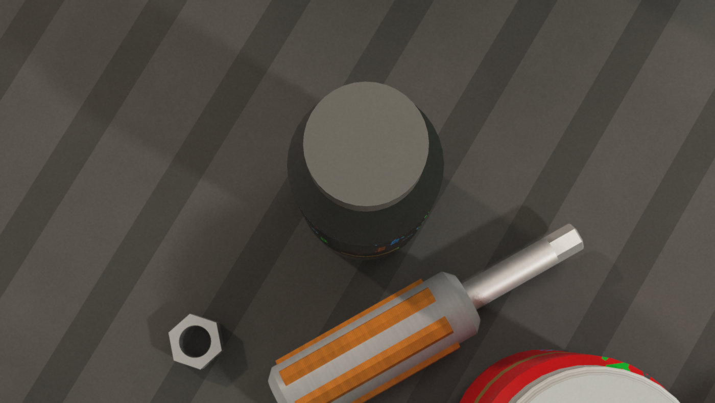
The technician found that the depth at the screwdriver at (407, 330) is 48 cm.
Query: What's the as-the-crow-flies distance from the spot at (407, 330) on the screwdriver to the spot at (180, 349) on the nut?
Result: Straight line: 10.1 cm.
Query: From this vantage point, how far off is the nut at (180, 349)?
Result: Depth: 50 cm.
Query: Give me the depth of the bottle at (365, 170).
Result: Depth: 36.2 cm.
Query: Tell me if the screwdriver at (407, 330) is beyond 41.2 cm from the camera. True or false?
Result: true
